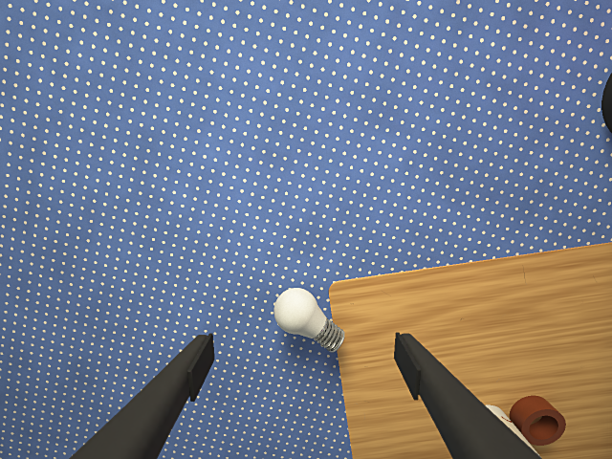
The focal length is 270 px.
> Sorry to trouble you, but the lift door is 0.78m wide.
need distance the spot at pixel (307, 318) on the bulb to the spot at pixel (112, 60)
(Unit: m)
A straight line from the spot at pixel (307, 318) on the bulb to the spot at pixel (112, 60) would be 0.299m long.
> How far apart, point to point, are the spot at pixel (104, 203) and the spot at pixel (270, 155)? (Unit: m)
The segment joining the spot at pixel (104, 203) and the spot at pixel (270, 155) has a length of 0.176m.
